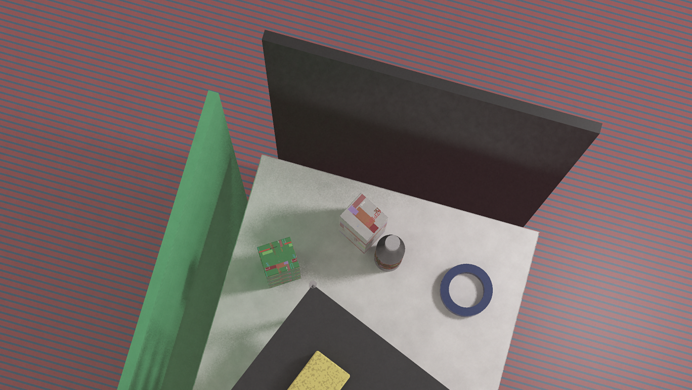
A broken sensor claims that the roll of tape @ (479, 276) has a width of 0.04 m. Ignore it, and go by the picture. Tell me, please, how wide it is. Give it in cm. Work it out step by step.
Distance ≈ 338.1 cm
Edge pixels: (447, 271), (484, 308)
Span in pixels = √((484 - 447)² + (308 - 271)²) = 52 px
Focal length ≈ 1590 px
Real span = distance · span in pixels / focal length = 338.1 · 52 / 1590 = 11.1 cm
